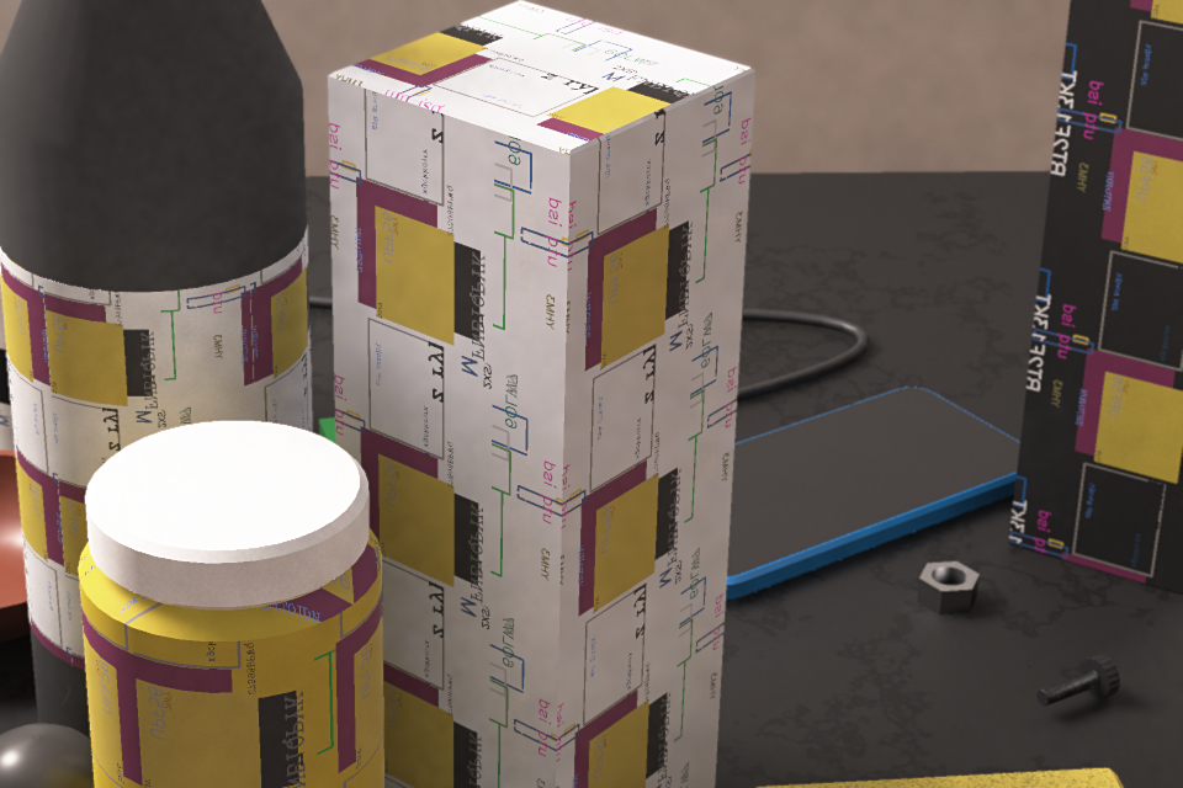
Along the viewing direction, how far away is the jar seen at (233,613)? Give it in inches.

About 22.5 inches.

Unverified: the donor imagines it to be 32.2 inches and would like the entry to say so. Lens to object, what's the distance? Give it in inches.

About 22.5 inches.

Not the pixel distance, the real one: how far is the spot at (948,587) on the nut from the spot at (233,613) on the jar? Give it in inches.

About 11.2 inches.

